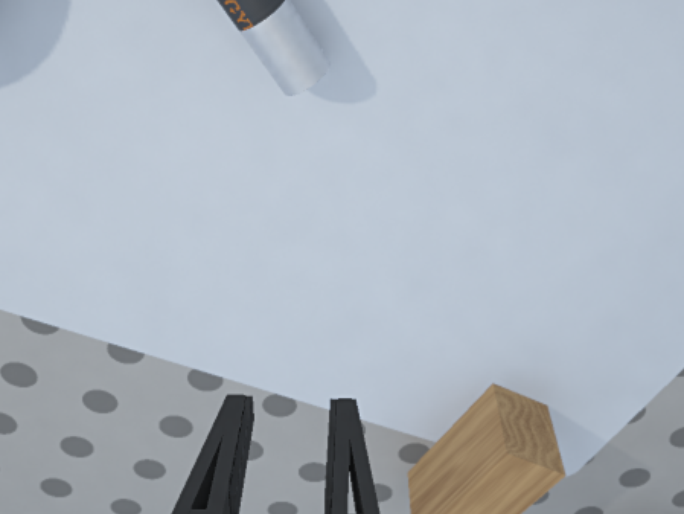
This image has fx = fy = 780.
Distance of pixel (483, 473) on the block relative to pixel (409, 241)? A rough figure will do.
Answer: Approx. 12 cm
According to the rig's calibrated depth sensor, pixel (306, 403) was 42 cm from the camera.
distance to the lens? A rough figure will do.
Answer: 42 cm
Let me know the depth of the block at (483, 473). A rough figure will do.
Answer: Approx. 38 cm
